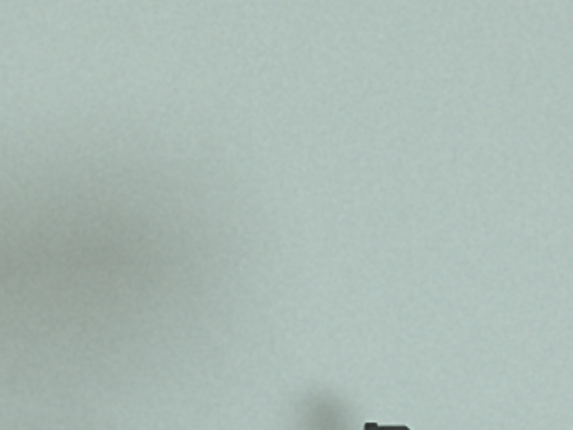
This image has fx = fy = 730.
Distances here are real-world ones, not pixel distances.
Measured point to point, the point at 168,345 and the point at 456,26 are 9.6cm apart.
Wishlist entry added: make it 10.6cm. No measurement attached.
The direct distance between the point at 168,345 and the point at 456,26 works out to 9.6cm.
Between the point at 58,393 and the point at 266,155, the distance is 7.4cm.
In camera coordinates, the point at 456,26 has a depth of 16.7cm.
